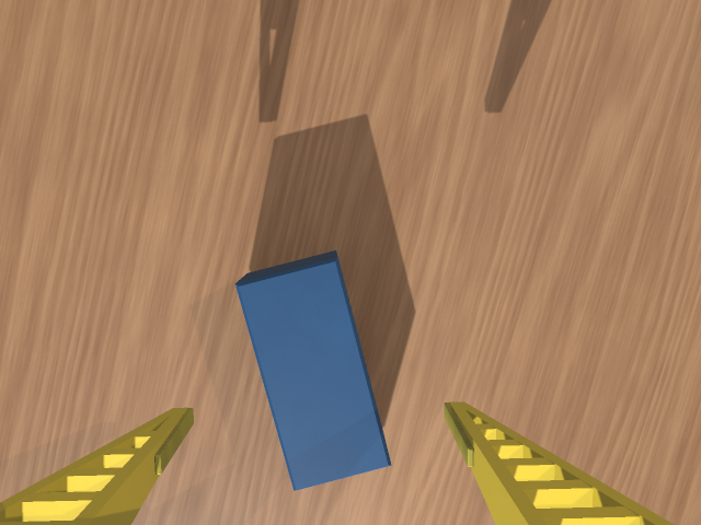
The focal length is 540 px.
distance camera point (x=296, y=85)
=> 20.7 cm
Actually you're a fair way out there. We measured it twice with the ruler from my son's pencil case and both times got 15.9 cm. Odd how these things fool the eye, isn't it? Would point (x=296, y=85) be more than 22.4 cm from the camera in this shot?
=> no
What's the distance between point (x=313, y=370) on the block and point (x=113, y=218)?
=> 7.5 cm
